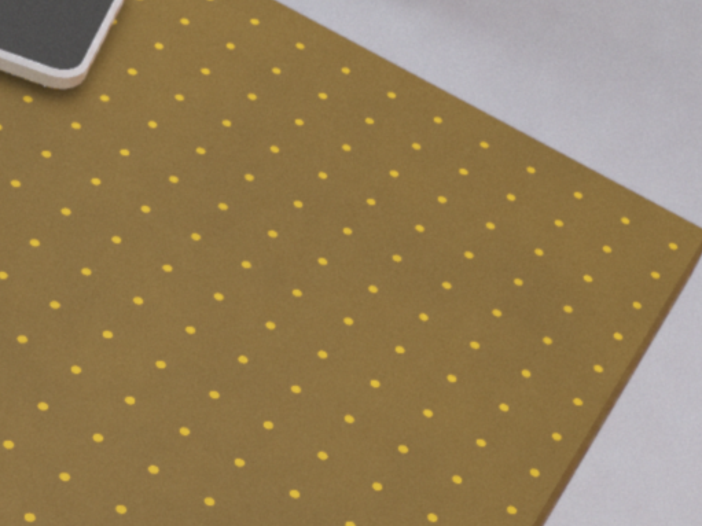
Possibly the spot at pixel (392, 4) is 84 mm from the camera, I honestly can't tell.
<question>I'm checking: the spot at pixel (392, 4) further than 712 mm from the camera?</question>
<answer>Yes</answer>
